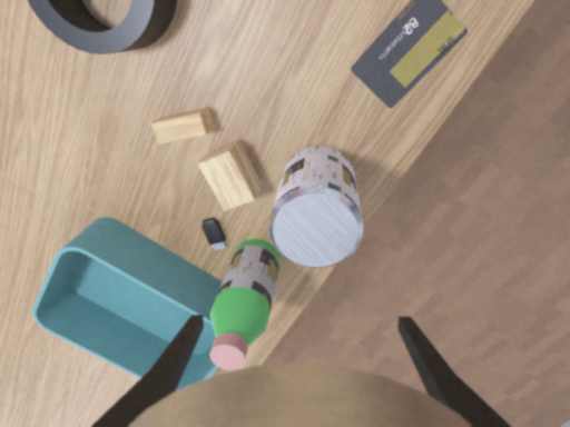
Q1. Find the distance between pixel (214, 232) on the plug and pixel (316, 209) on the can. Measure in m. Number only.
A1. 0.176

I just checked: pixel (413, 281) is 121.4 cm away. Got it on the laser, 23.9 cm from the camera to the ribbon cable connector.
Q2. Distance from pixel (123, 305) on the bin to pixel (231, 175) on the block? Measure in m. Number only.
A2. 0.269

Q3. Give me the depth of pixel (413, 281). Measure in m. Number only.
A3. 1.214

